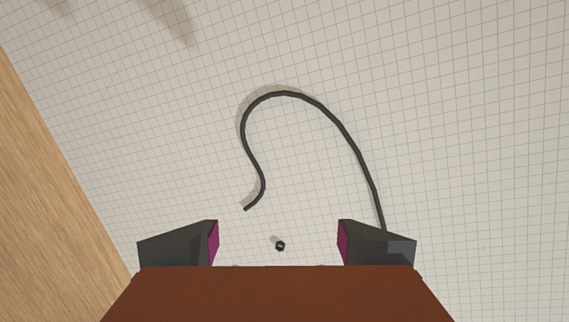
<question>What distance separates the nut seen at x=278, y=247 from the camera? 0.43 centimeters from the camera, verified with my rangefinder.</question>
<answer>Roughly 27 centimeters. The 0.43 centimeters figure must have the wrong number or unit.</answer>
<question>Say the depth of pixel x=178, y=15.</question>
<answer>21 centimeters</answer>
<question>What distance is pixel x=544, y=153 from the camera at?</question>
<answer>20 centimeters</answer>
